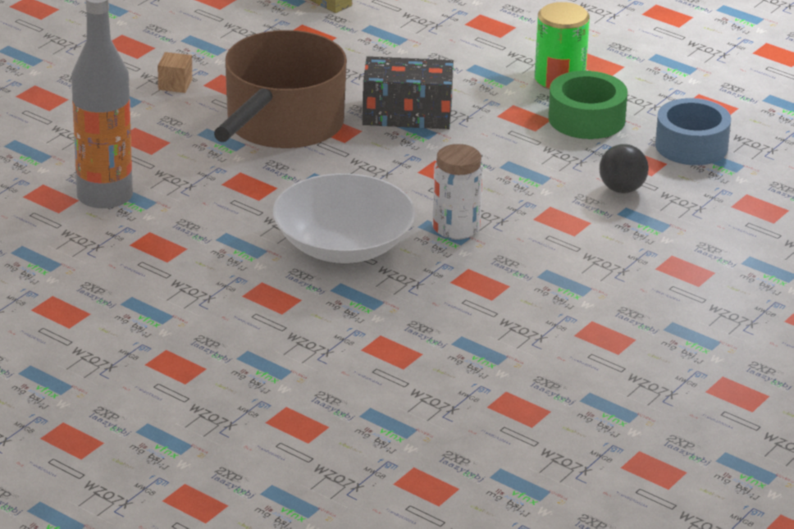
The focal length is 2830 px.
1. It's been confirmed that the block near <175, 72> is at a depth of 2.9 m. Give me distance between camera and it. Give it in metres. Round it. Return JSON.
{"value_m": 2.9}
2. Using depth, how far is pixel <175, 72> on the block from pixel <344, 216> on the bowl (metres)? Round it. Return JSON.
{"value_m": 0.3}
